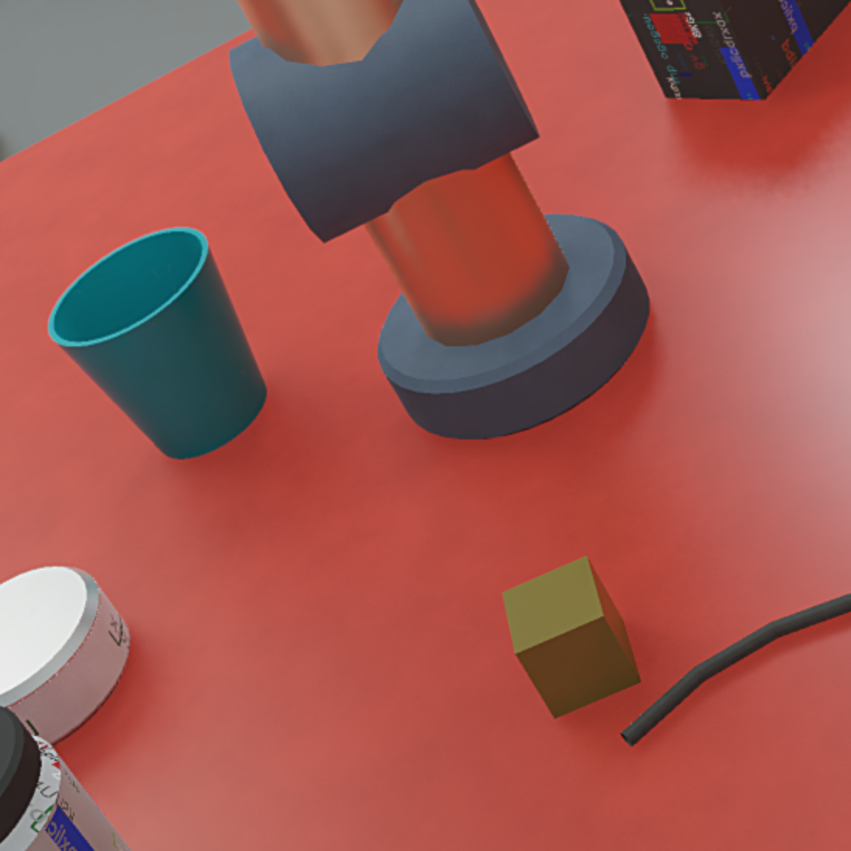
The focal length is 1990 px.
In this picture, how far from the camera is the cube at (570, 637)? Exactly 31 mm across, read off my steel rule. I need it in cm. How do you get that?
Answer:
Actual size ≈ 3.1 cm, as given
Endpoints: (519, 660), (620, 615)
Apparent size = √((620 - 519)² + (660 - 615)²) = 111 px
Distance = focal length × actual size / apparent size = 1990 × 3.1 / 111 = 55.6 cm
